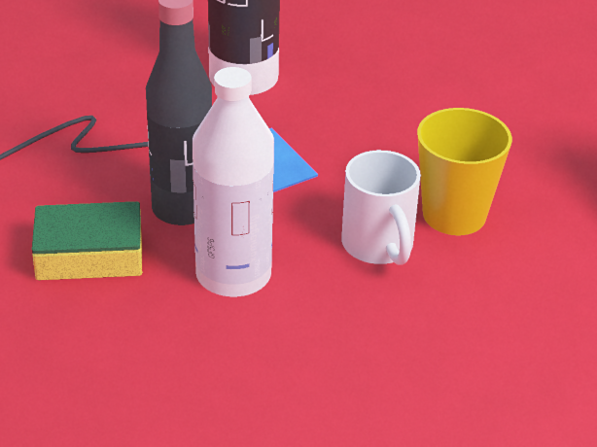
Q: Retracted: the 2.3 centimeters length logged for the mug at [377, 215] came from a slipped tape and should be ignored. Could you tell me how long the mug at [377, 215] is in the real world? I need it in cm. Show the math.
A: Depth ~ 122.9 cm
Edge pixels: (377, 263), (384, 151)
Size in the image = sqrt((384 - 377)**2 + (263 - 151)**2) = 112 px
Focal length ~ 1340 px
True size = depth * size in the image / focal length = 122.9 * 112 / 1340 = 10.3 cm
